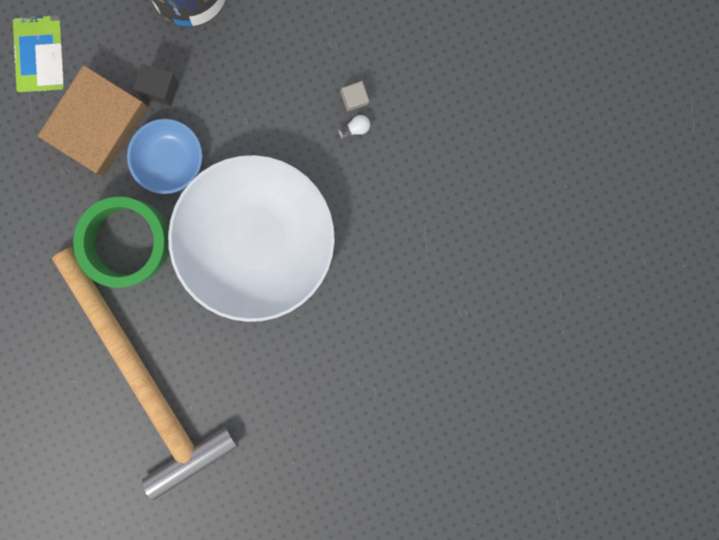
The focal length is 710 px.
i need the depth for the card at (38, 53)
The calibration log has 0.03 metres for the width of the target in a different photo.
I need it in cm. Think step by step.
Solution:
Actual size ≈ 5.3 cm
Endpoints: (14, 55), (60, 52)
Apparent size = √((60 - 14)² + (55 - 52)²) = 46 px
Depth = focal length · actual size / apparent size = 710 · 5.3 / 46 = 81.8 cm
